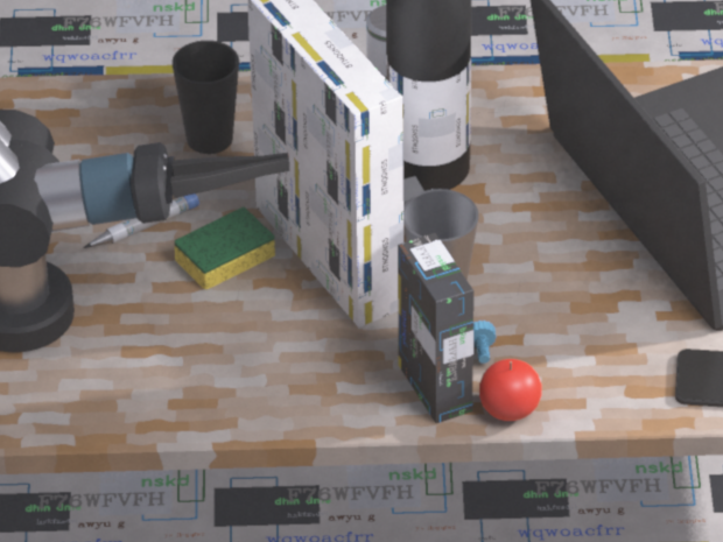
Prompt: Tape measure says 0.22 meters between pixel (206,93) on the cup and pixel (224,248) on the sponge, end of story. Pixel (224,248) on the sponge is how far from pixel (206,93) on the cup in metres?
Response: 0.22

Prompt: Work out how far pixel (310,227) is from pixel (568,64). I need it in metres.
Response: 0.38

